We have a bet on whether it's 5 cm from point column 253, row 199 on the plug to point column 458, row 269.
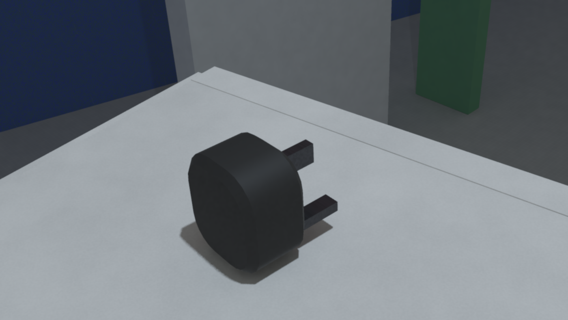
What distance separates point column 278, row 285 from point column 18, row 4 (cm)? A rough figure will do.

283 cm.

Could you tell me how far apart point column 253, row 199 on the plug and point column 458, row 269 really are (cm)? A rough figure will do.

7 cm.

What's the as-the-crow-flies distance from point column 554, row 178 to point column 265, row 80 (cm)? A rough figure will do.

112 cm.

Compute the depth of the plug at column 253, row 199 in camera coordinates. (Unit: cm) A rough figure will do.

22 cm.

